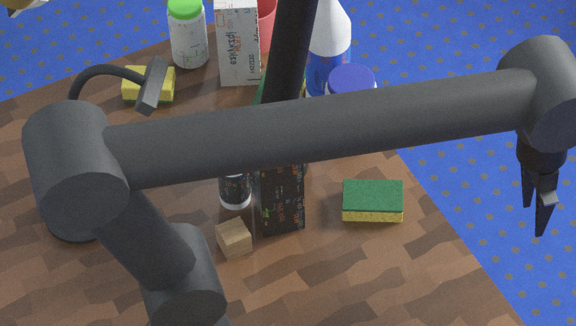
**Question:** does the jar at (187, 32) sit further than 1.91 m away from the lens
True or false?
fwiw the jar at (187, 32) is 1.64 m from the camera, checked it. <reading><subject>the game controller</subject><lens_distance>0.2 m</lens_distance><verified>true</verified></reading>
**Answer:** false

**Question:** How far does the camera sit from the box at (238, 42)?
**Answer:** It's 1.61 m away.

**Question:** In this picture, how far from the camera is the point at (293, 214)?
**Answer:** Depth: 1.5 m.

